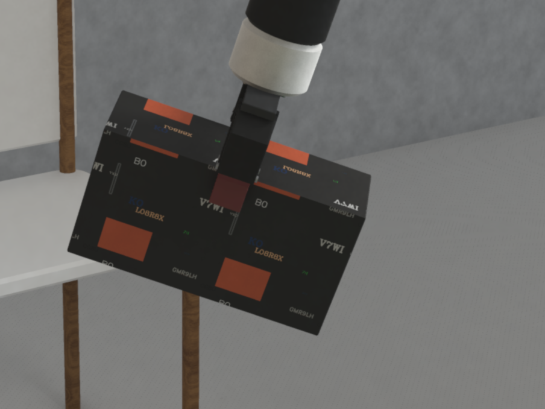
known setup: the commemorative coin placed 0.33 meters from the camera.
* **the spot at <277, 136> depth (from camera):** 4.4 meters.
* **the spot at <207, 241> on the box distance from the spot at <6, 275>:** 1.34 meters.
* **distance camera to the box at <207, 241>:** 1.13 meters.
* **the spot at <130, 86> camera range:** 4.07 meters.
